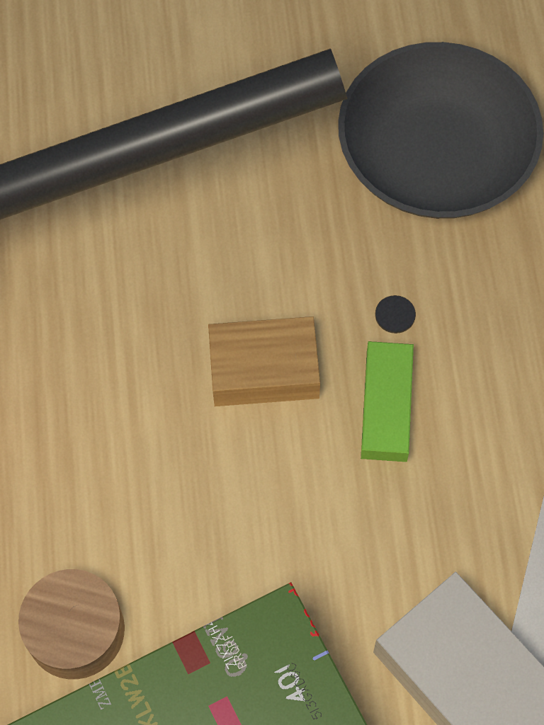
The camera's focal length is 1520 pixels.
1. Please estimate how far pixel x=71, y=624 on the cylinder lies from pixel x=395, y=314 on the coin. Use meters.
0.208 metres
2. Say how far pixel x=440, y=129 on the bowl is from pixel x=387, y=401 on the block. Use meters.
0.151 metres
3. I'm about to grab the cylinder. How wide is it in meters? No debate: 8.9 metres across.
About 0.041 metres, going by the photo. Is 8.9 metres a typo?
